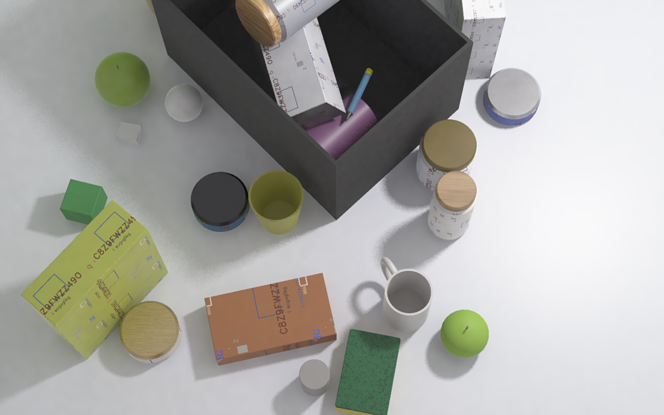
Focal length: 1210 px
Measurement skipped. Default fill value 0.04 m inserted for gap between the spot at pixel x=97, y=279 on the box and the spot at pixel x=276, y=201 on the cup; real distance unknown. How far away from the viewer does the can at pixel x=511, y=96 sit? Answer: 1.82 m
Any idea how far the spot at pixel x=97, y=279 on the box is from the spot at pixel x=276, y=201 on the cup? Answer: 0.34 m
